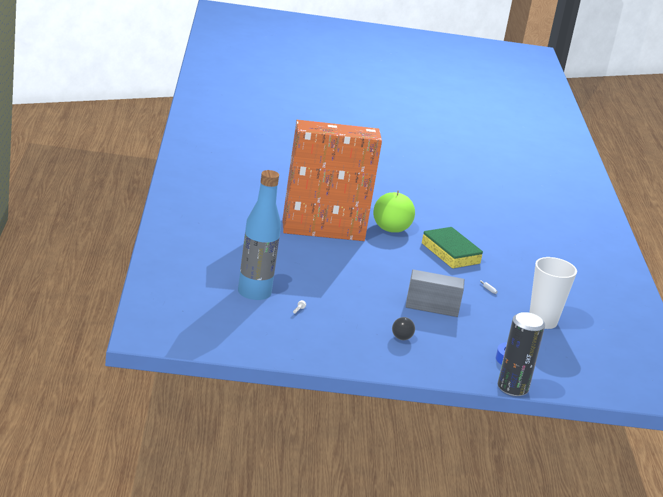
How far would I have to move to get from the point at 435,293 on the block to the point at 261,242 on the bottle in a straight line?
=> 1.1 feet
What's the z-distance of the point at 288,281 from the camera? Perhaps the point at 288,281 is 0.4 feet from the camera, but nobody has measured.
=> 8.2 feet
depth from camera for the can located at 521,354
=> 7.3 feet
